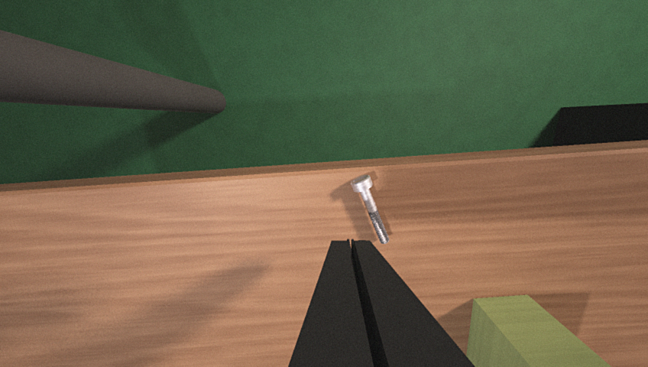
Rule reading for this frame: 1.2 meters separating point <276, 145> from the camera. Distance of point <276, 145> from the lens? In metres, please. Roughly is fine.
1.2
